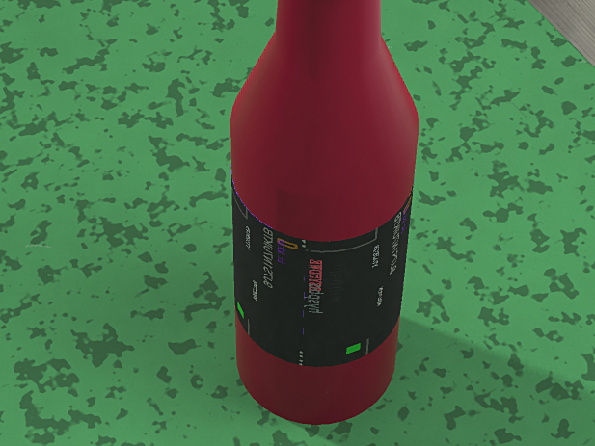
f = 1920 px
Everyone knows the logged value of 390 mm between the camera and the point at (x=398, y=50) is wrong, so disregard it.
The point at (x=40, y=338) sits 723 mm from the camera.
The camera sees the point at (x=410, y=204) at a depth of 629 mm.
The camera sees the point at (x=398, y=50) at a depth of 811 mm.
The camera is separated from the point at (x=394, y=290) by 656 mm.
